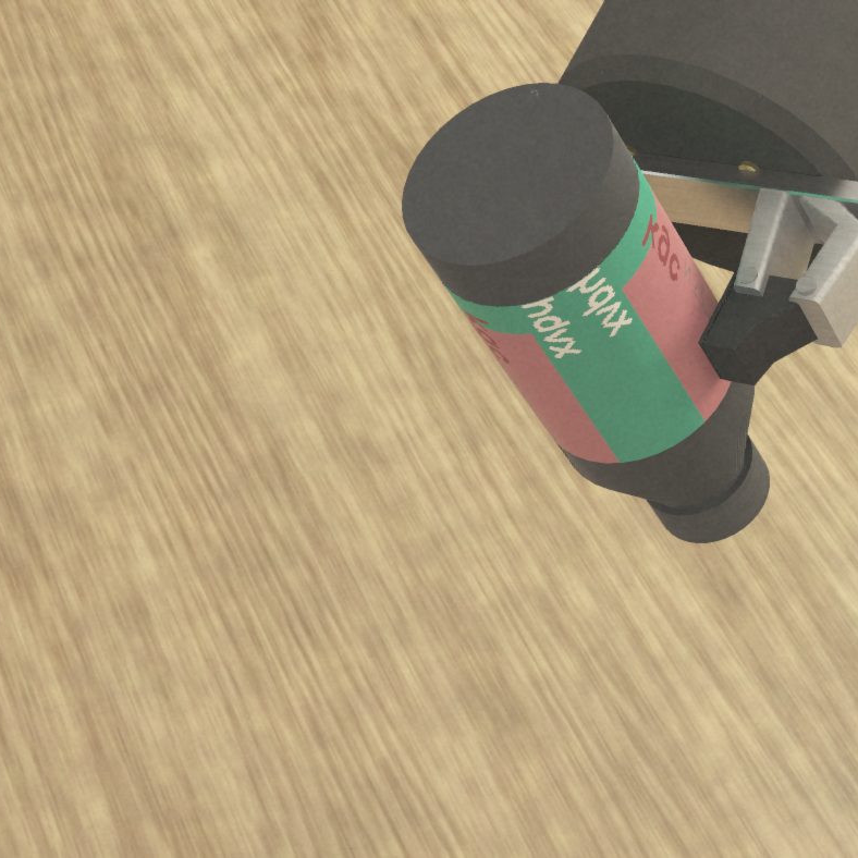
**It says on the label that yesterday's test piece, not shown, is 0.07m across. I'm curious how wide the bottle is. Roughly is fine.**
Width-wise, the bottle comes in at 0.05m.

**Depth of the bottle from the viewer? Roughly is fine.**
The depth of the bottle is 0.58m.

